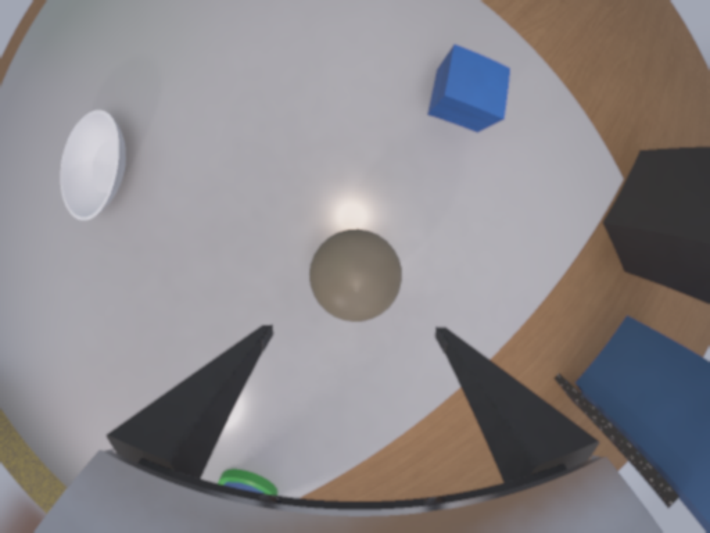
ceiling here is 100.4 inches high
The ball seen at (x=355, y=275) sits 6.6 inches from the camera.
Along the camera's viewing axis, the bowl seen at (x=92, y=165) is 7.8 inches out.
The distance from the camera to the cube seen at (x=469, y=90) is 6.2 inches.
